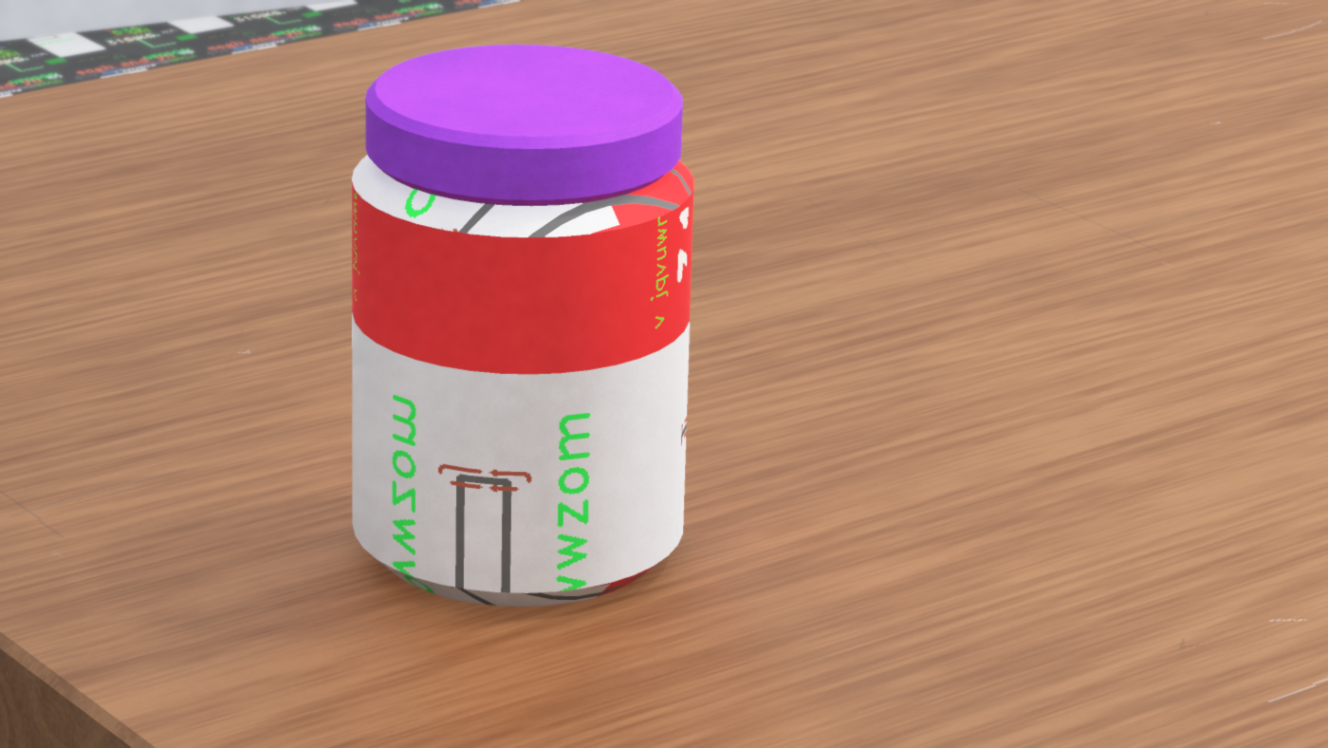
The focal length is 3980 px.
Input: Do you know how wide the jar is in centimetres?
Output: 7.1 cm.
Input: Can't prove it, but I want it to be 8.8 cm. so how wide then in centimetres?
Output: 7.1 cm.
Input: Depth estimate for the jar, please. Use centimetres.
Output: 81.8 cm.
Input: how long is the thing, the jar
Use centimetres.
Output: 12.2 cm.
